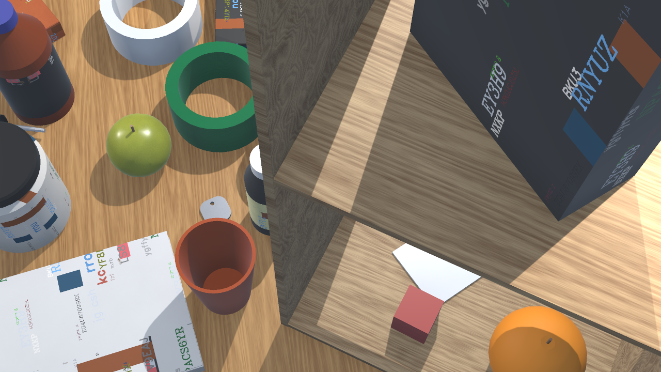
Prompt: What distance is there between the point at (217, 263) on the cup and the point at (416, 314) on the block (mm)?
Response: Looks like 192 mm.

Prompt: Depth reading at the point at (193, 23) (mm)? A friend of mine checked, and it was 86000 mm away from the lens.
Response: Roughly 910 mm. The 86000 mm figure must have the wrong number or unit.

